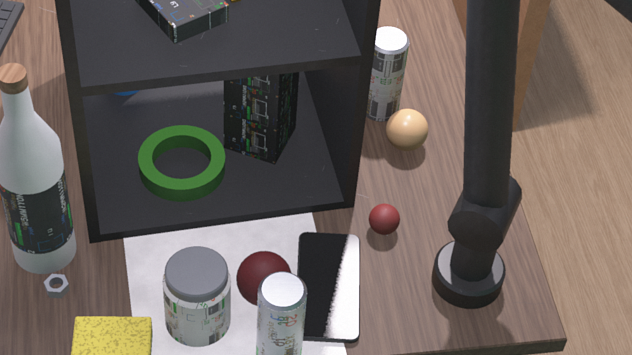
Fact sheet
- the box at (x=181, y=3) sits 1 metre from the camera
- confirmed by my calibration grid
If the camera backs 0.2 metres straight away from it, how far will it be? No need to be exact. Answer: 1.2 metres.
